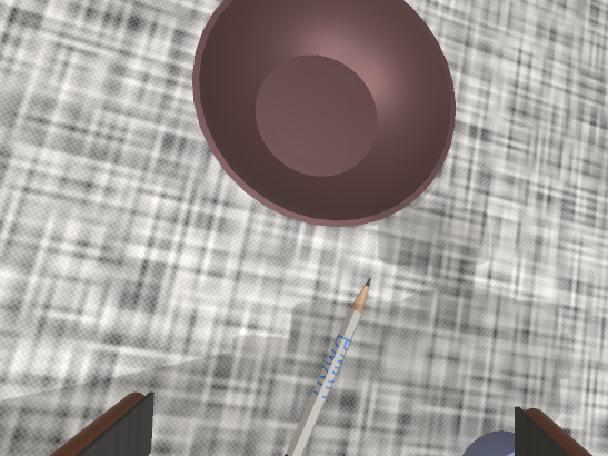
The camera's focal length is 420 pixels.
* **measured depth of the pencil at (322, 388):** 21.9 cm
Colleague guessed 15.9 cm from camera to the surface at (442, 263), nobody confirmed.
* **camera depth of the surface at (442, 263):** 24.7 cm
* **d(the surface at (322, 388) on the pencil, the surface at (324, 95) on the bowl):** 15.8 cm
